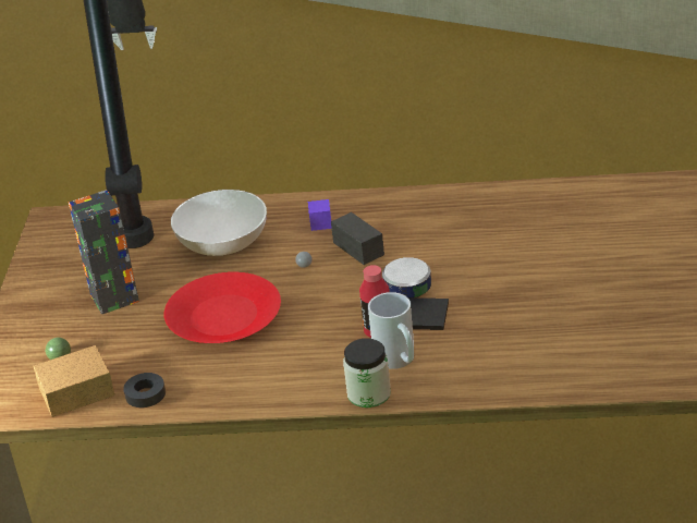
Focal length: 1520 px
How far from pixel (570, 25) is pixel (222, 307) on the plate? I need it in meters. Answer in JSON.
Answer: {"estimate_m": 2.9}
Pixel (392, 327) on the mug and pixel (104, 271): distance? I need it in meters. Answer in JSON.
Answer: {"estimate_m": 0.55}
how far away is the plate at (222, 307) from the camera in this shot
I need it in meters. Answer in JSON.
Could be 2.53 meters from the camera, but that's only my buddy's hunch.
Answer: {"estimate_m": 2.67}
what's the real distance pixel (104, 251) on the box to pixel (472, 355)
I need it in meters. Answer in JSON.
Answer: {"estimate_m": 0.66}
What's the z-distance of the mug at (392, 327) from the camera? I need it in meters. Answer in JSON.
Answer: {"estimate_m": 2.44}
